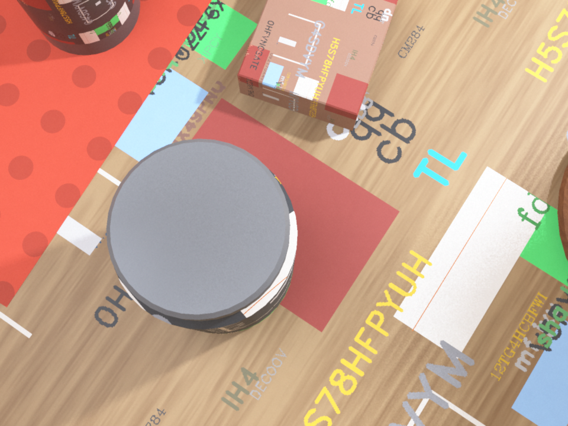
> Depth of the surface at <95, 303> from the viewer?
It's about 38 centimetres away.
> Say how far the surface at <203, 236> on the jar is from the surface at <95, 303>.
Just about 14 centimetres.
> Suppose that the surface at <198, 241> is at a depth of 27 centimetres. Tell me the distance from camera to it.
Based on your figure, 27 centimetres.
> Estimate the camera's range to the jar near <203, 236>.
The depth is 27 centimetres.
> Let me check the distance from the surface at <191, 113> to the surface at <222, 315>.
It comes to 17.5 centimetres.
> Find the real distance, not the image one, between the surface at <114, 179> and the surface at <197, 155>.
I get 13.6 centimetres.
